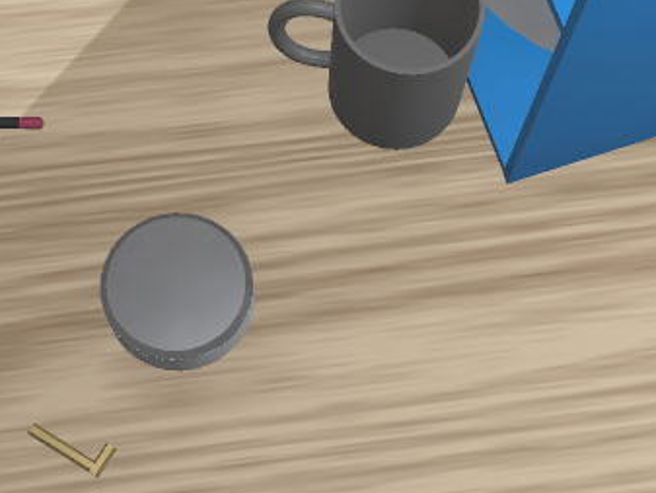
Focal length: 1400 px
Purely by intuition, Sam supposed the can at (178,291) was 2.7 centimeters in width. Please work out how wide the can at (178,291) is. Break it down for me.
Depth ~ 77.3 cm
Edge pixels: (110, 325), (246, 257)
Size in the image = sqrt((246 - 110)**2 + (325 - 257)**2) = 152 px
Actual size = depth * size in the image / focal length = 77.3 * 152 / 1400 = 8.4 cm
